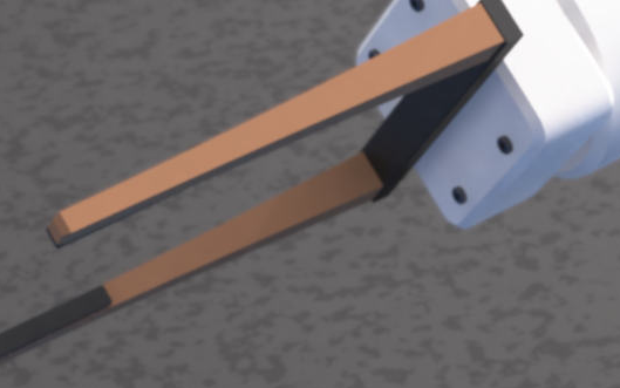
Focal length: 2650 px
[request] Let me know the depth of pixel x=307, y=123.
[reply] Pixel x=307, y=123 has a depth from the camera of 61.8 cm.
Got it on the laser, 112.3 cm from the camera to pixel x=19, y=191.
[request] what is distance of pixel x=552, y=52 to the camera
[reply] Along the camera's viewing axis, pixel x=552, y=52 is 66.4 cm out.
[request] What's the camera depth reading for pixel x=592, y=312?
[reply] In camera coordinates, pixel x=592, y=312 has a depth of 97.7 cm.
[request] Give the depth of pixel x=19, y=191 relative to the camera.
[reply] The range from the camera to pixel x=19, y=191 is 112.3 cm.
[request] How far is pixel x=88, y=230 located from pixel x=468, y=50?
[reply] From pixel x=88, y=230 to pixel x=468, y=50 it is 10.5 cm.
